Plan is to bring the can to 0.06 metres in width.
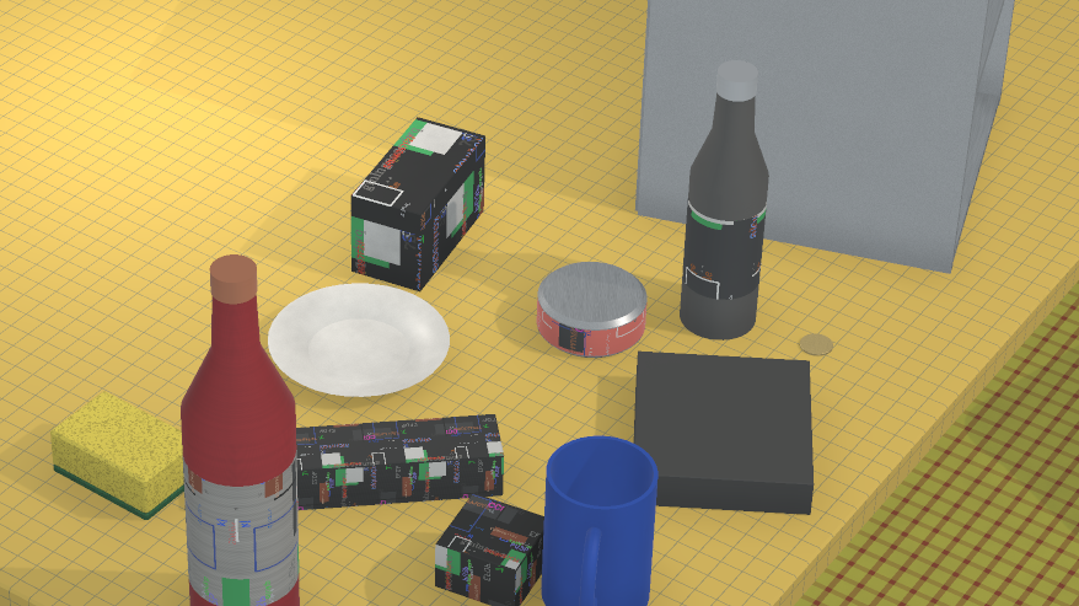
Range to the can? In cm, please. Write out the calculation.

Actual size ≈ 8.3 cm
Edges: (537, 309), (645, 309)
Size in pixels = 645 − 537 = 108 px
Focal length ≈ 3080 px
Depth = focal length × actual size ÷ size in pixels = 3080 × 8.3 ÷ 108 = 236.7 cm
